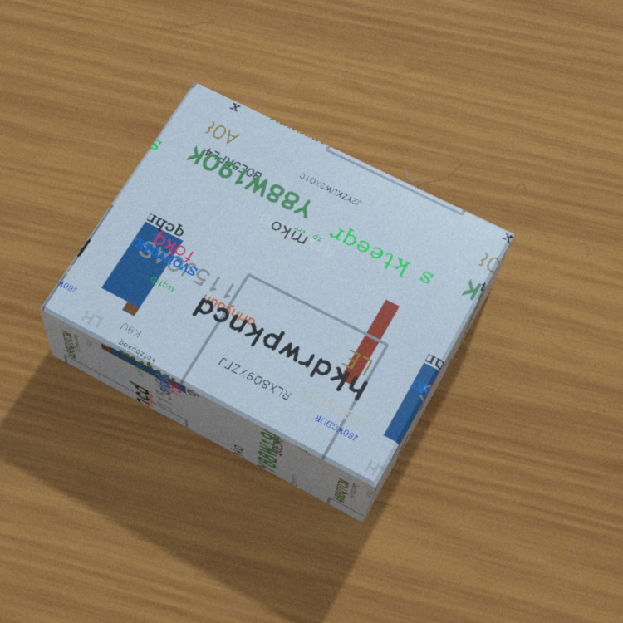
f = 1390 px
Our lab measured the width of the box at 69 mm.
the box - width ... 69 mm
